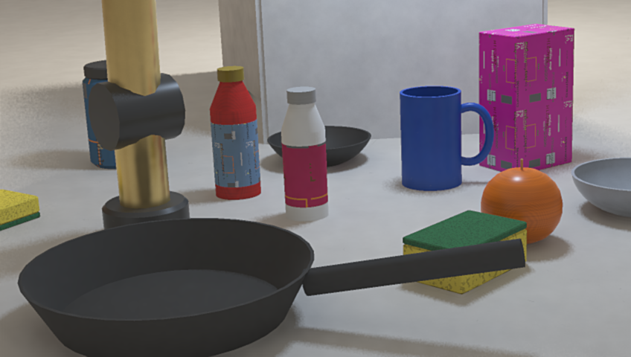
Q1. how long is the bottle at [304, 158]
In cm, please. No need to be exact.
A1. 14 cm

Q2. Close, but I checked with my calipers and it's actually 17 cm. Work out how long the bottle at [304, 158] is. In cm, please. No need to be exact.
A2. 17 cm

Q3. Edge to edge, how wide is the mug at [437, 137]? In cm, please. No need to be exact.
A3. 13 cm

